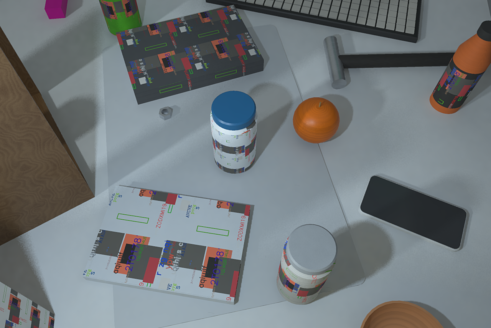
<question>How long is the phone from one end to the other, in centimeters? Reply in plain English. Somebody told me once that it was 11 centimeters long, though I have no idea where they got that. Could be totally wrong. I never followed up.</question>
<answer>It's 15.1 centimeters long.</answer>
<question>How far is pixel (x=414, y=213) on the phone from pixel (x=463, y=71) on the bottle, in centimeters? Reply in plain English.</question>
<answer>23.6 centimeters or so.</answer>
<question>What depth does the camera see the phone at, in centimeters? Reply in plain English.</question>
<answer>It's 63.1 centimeters away.</answer>
